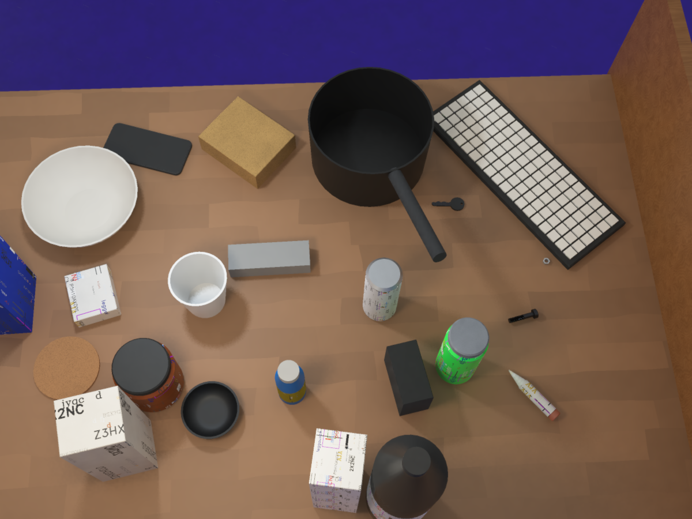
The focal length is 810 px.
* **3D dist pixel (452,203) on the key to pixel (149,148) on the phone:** 522 mm
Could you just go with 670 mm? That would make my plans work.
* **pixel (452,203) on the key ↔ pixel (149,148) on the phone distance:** 522 mm
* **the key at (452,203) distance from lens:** 1347 mm
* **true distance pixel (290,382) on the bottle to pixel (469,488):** 303 mm
